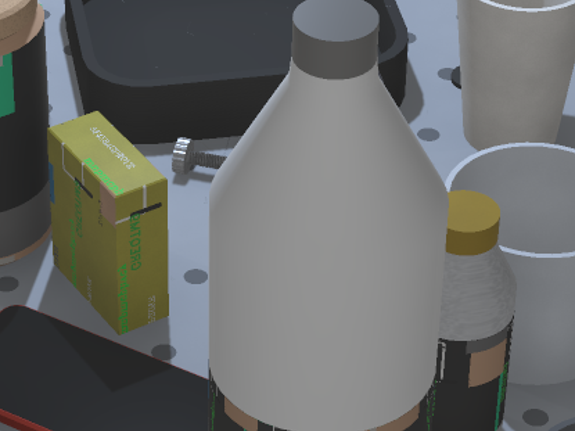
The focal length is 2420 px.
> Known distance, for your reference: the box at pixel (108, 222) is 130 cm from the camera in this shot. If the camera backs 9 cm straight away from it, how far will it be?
139 cm
